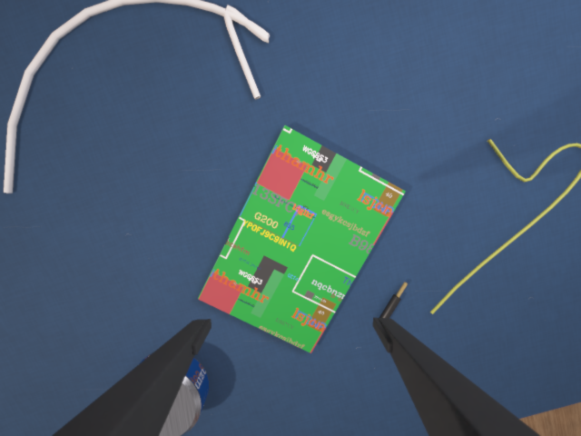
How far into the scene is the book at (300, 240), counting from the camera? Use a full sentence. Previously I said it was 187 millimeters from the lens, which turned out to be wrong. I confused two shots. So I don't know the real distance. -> The book at (300, 240) has a depth from the camera of 258 millimeters.
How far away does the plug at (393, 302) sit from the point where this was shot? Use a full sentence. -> The z-distance from the camera to the plug at (393, 302) is 270 millimeters.
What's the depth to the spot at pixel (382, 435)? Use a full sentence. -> The spot at pixel (382, 435) sits 303 millimeters from the camera.
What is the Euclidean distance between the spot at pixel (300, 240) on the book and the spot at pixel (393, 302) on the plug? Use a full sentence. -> Going straight from the spot at pixel (300, 240) on the book to the spot at pixel (393, 302) on the plug covers 122 millimeters.
